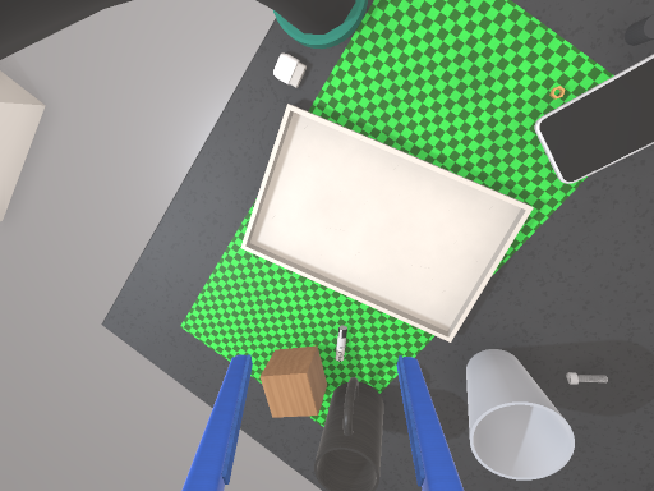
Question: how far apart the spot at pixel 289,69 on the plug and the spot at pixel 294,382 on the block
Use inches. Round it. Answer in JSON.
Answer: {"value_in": 13}

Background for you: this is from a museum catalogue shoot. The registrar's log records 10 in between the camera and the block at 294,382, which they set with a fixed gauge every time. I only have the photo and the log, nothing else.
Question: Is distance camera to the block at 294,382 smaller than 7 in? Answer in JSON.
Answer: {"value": false}

